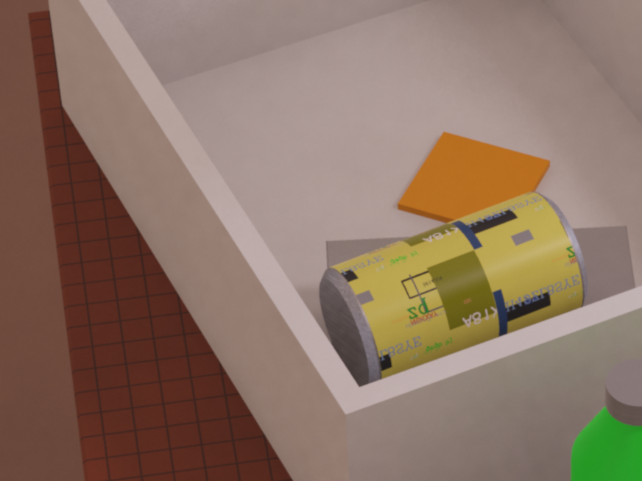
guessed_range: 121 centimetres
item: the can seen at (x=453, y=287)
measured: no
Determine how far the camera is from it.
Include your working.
Actual size ~ 13.3 cm
Edges: (327, 331), (577, 242)
Size in the image = sqrt((577 - 327)**2 + (331 - 242)**2) = 265 px
Focal length ~ 3200 px
Distance from the camera = focal length * actual size / size in the image = 3200 * 13.3 / 265 = 160.6 cm
